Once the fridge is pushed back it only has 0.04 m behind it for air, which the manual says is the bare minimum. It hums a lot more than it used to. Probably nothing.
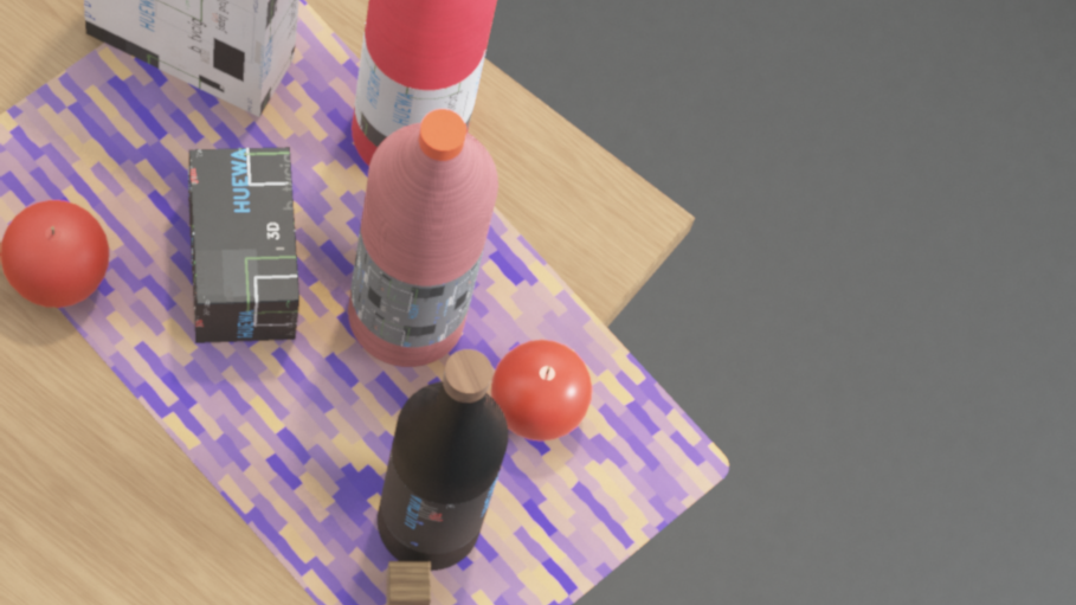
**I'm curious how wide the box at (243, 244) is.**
0.07 m

